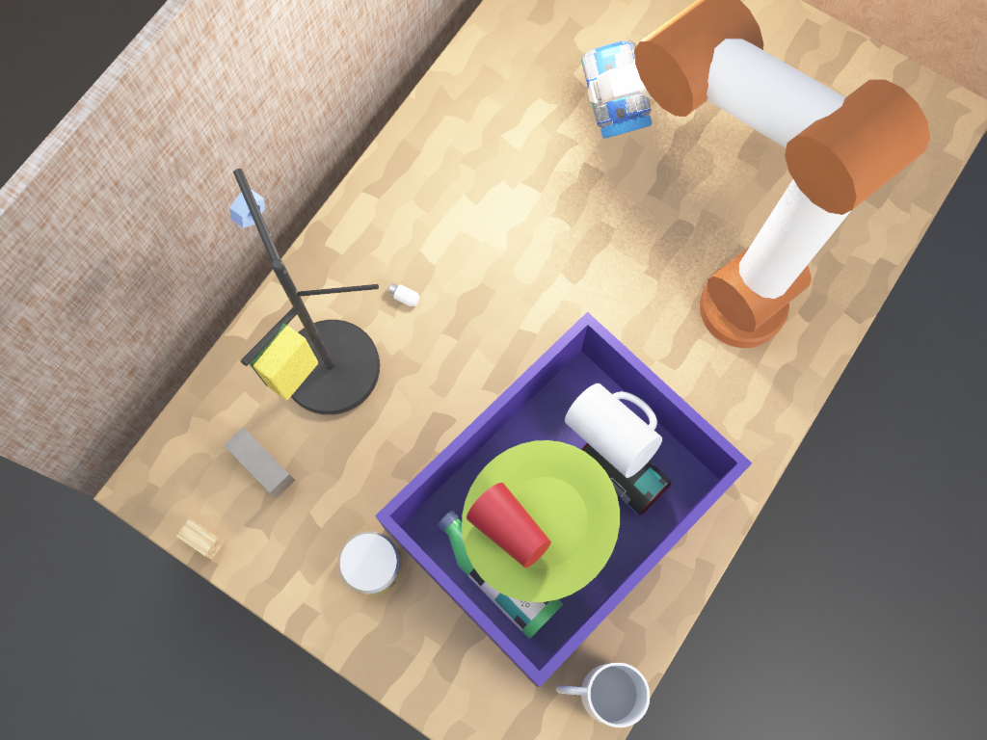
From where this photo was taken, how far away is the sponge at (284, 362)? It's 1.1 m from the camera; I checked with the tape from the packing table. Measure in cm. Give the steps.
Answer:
Distance from the camera ≈ 110.0 cm (your figure)
Answer: 110.0 cm
